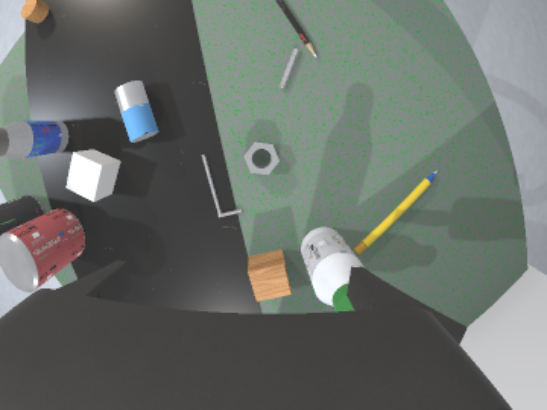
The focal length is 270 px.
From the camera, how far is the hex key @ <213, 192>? approximately 11.5in
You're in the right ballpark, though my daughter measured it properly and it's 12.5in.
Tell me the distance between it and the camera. 12.5in
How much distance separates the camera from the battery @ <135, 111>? approximately 10.2in
